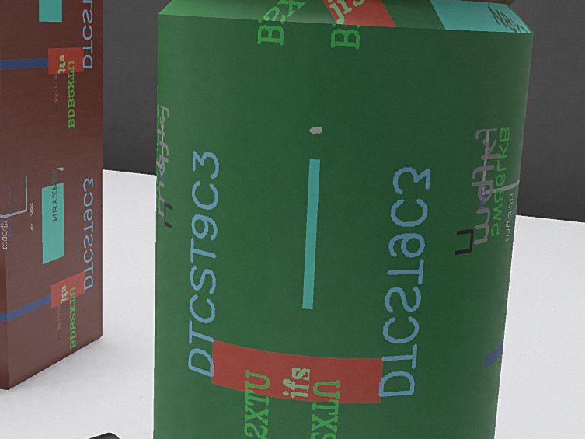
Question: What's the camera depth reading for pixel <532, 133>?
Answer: Looks like 75.8 centimetres.

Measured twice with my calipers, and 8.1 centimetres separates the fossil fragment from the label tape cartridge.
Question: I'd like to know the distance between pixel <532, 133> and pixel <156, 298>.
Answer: About 58.8 centimetres apart.

